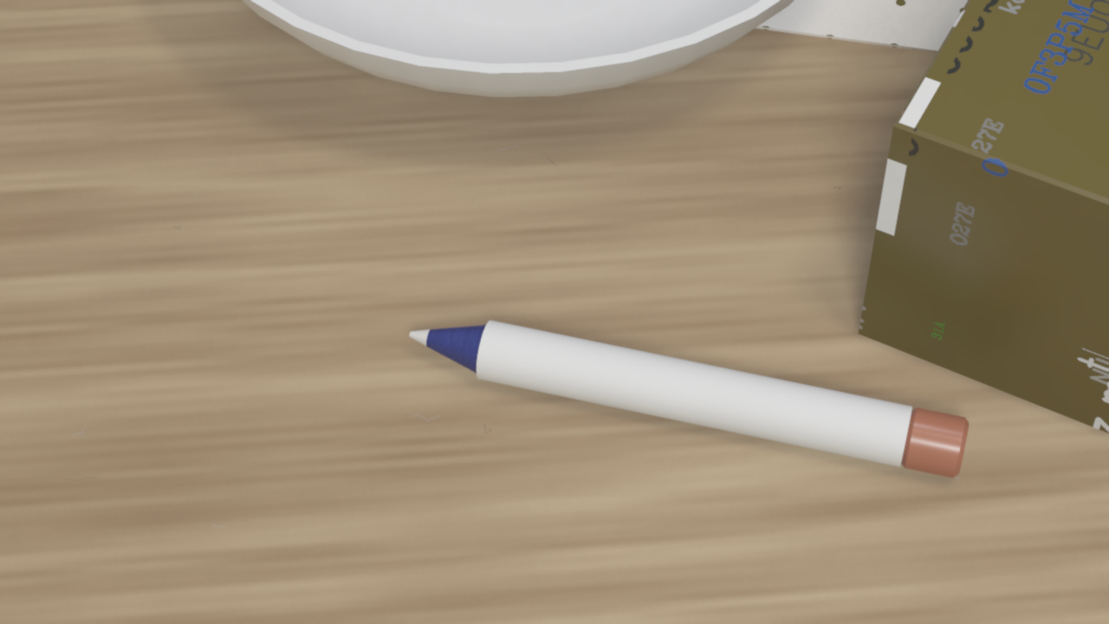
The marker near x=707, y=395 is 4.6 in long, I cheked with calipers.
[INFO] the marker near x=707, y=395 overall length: 4.6 in
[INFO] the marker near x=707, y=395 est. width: 0.5 in
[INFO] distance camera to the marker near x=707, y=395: 17.2 in
